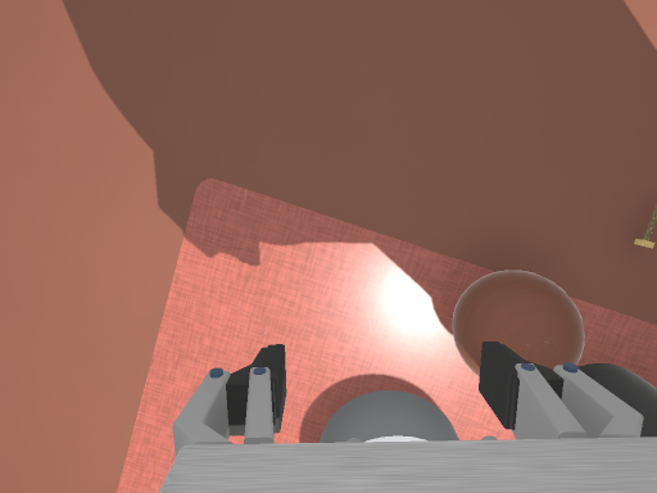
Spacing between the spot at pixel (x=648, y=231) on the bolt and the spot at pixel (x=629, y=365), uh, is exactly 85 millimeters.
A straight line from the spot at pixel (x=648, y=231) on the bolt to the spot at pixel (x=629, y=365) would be 85 millimeters long.
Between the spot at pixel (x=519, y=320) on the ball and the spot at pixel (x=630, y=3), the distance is 183 millimeters.
